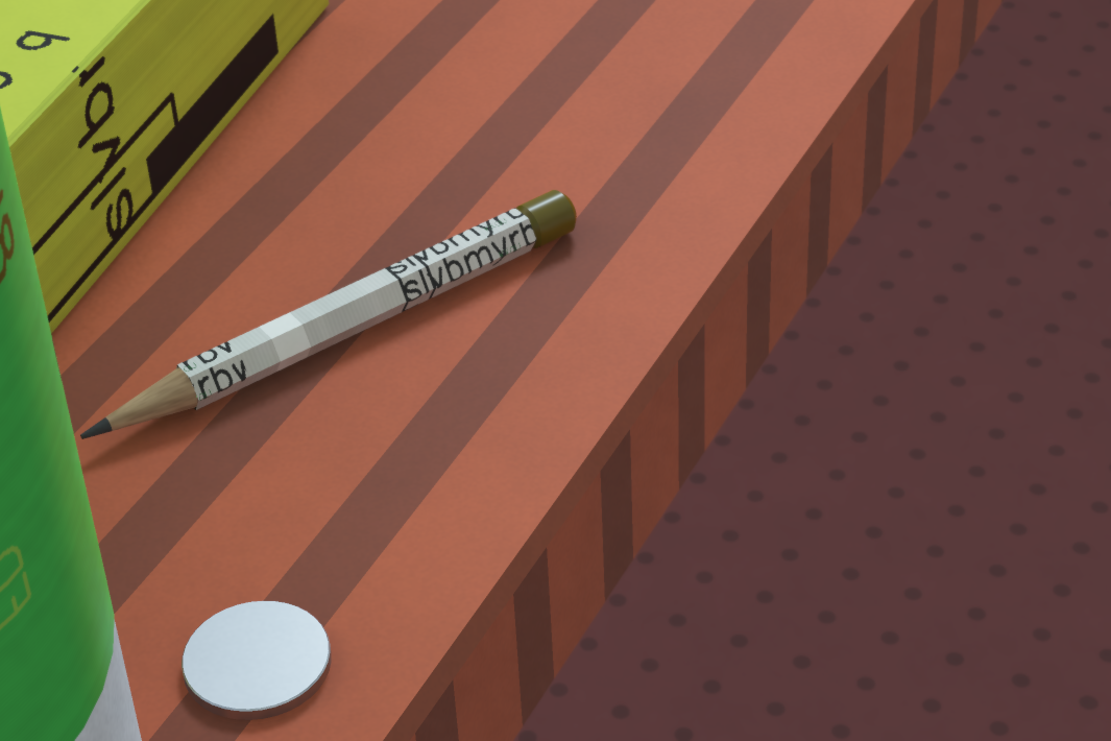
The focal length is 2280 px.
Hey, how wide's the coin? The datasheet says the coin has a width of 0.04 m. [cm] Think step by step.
True size = 4.0 cm (as stated)
There's nothing to calculate: the width is 4.0 cm.
